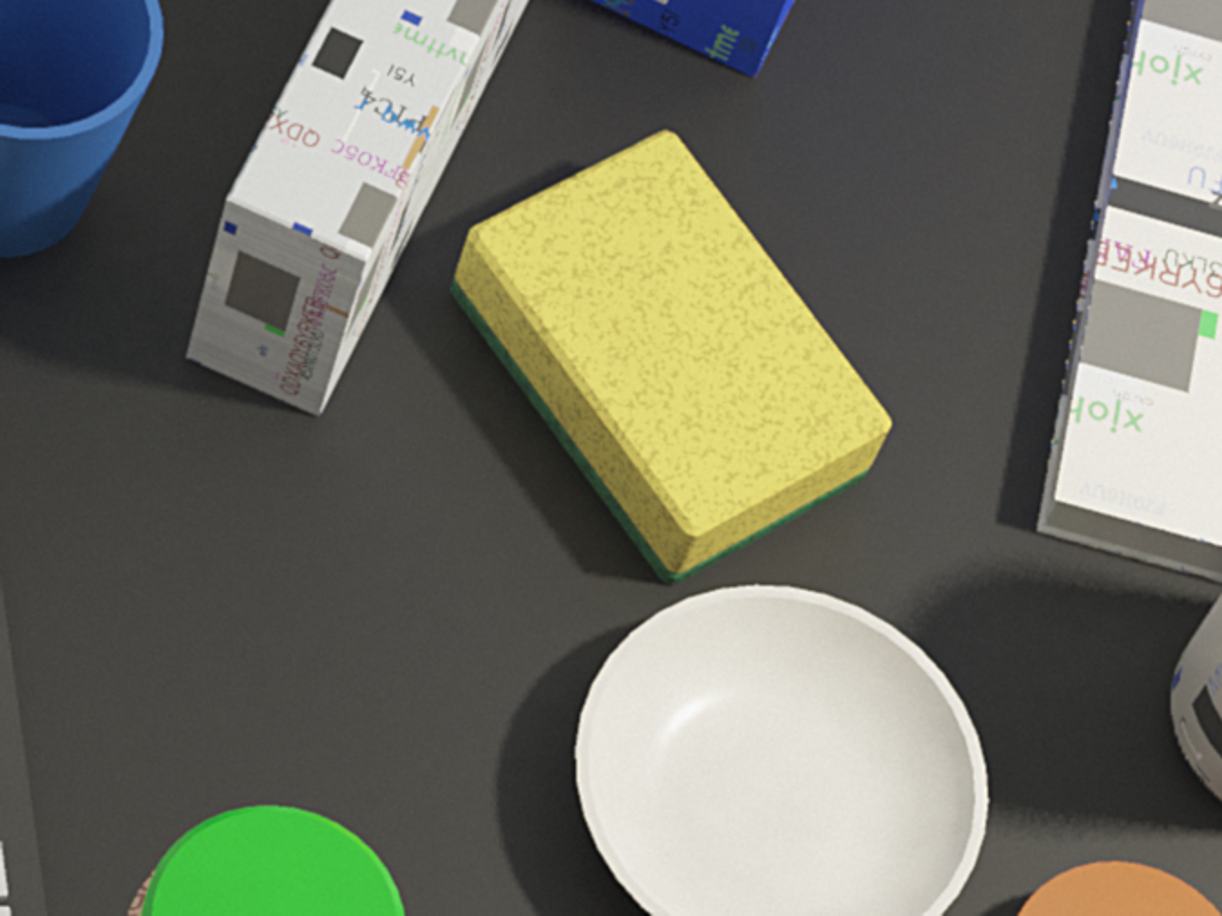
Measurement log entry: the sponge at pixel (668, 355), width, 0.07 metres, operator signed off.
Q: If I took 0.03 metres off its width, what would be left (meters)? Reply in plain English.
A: Going by the figure you gave, it's 0.04 metres.
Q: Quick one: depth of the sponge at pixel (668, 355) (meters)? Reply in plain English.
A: The camera is separated from the sponge at pixel (668, 355) by 1.3 metres.
